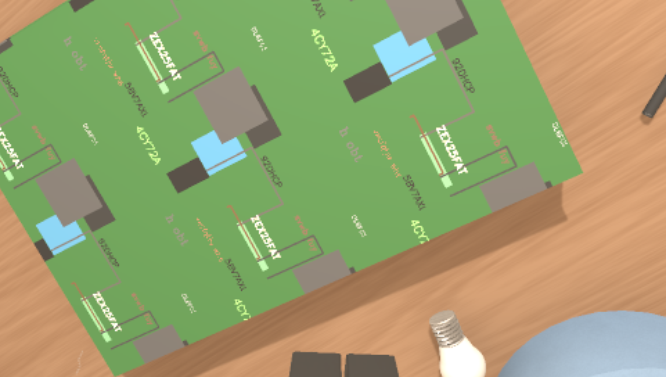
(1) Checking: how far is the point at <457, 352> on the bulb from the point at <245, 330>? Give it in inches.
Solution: 3.9 inches
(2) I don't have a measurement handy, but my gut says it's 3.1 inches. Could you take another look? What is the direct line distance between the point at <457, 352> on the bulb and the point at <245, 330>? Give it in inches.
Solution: 3.9 inches
